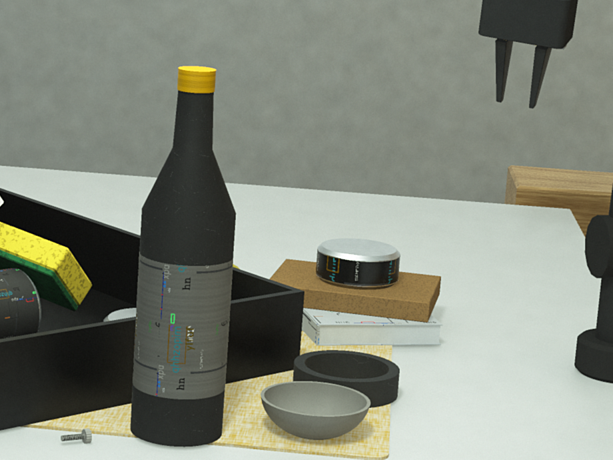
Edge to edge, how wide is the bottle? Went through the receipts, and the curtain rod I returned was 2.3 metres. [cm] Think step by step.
Distance ≈ 140.1 cm
Endpoints: (139, 253), (233, 259)
Size in the image = √((233 - 139)² + (259 - 253)²) = 94 px
Focal length ≈ 1750 px
True size = distance · size in the image / focal length = 140.1 · 94 / 1750 = 7.5 cm
